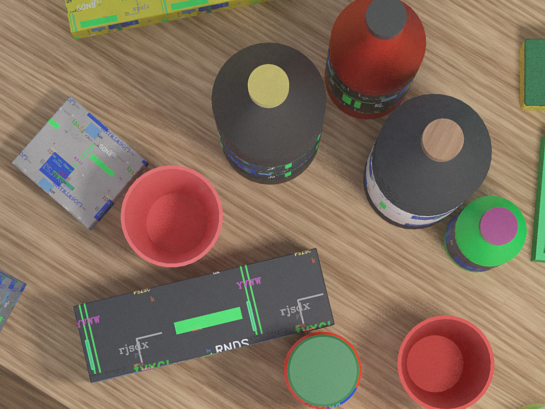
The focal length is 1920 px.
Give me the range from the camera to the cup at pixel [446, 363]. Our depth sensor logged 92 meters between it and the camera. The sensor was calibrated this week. It looks closer to 1.68 meters, so I'd double-check that 92 meters.
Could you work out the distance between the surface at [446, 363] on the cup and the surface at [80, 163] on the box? 0.36 meters.
